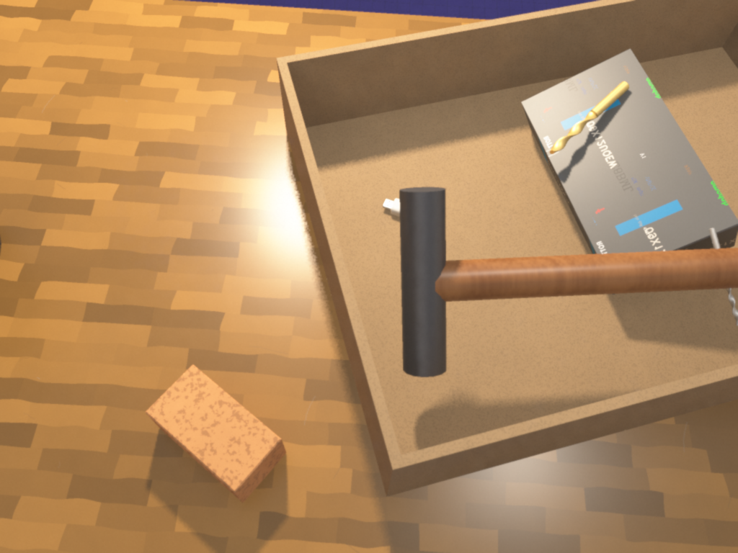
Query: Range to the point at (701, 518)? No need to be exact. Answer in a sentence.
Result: The distance between the lens and the point at (701, 518) is 41 centimetres.
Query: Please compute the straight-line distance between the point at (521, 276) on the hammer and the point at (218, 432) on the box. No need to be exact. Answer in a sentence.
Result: In the real scene, the point at (521, 276) on the hammer and the point at (218, 432) on the box are separated by 20 centimetres, point to point.
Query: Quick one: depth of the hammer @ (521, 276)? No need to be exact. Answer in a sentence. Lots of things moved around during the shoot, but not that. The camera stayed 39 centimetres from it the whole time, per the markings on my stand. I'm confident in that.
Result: The hammer @ (521, 276) has a depth from the camera of 39 centimetres.
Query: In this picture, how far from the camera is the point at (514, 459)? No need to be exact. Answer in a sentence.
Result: The distance between the lens and the point at (514, 459) is 42 centimetres.
